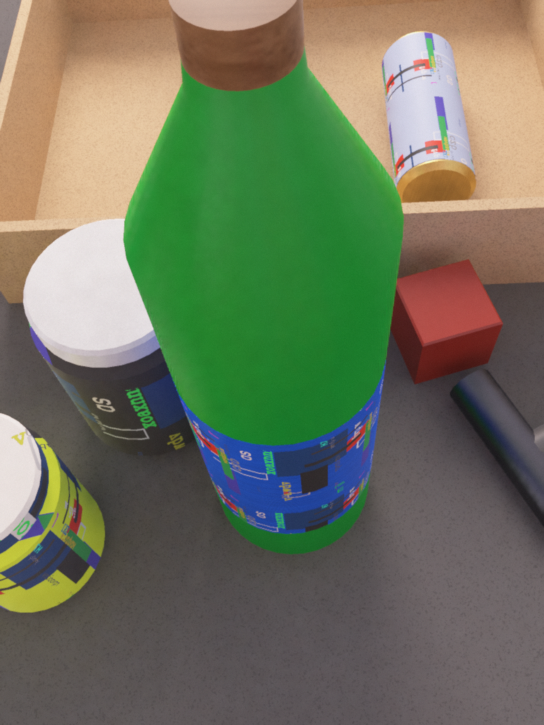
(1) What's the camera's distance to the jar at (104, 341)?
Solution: 34.6 centimetres
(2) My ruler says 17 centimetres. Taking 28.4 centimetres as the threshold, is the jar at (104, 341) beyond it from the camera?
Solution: No
